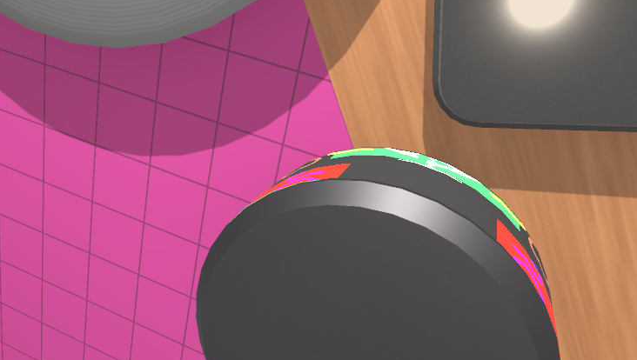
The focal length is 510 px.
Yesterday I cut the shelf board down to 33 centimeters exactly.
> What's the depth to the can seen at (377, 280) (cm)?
10.4 cm.
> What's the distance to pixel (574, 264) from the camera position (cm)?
12.5 cm.
